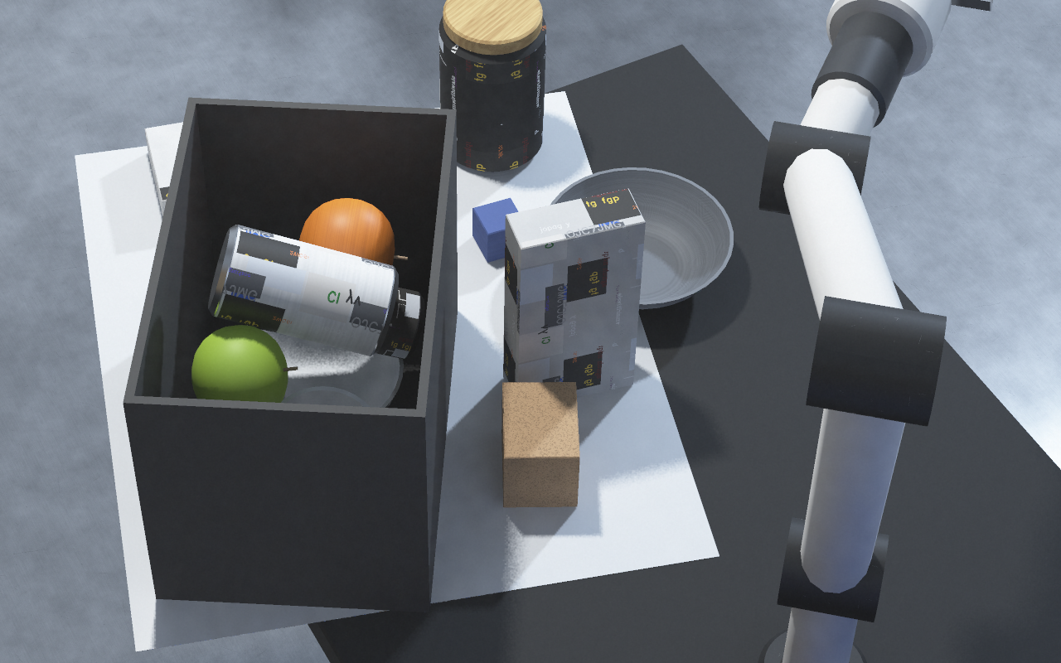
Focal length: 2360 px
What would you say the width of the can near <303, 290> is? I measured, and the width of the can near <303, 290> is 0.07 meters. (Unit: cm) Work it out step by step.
Real span = 7.0 cm (from the question)
There's nothing to calculate: the width is 7.0 cm.
